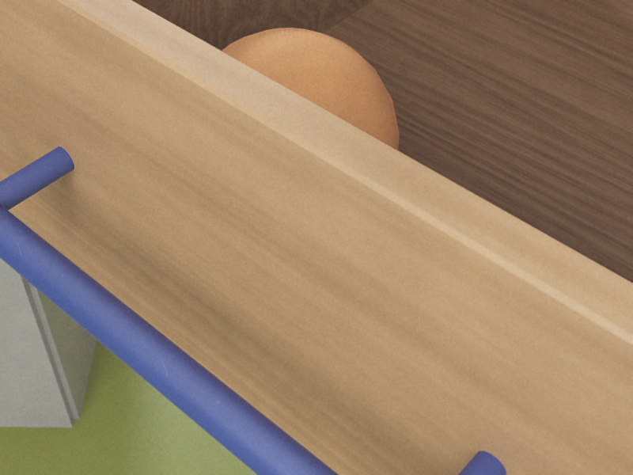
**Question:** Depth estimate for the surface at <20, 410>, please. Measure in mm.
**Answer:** Close to 588 mm.

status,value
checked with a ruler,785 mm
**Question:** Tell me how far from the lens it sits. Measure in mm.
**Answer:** According to the information above, 785 mm.

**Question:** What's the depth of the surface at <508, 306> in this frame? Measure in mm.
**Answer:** 222 mm.

